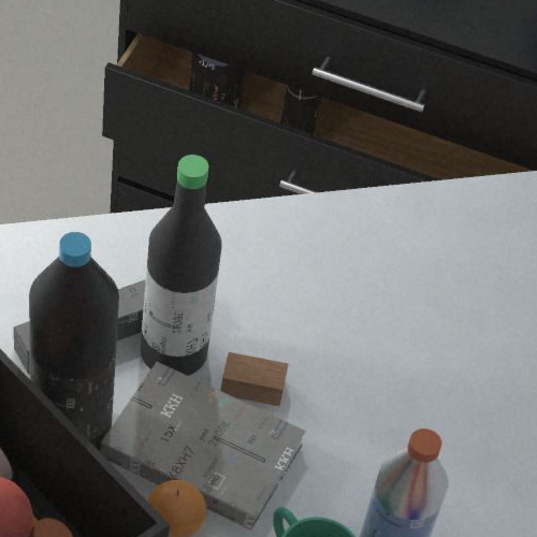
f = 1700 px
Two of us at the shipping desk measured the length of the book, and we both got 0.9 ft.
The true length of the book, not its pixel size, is 0.9 ft.
